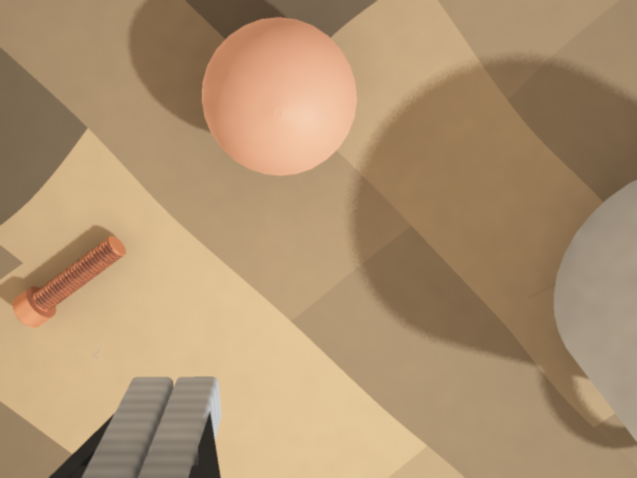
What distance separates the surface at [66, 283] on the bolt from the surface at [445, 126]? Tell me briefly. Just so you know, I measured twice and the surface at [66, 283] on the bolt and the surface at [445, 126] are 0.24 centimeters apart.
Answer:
I think there's been a mix-up: it looks like 13.3 centimeters, not 0.24 centimeters.
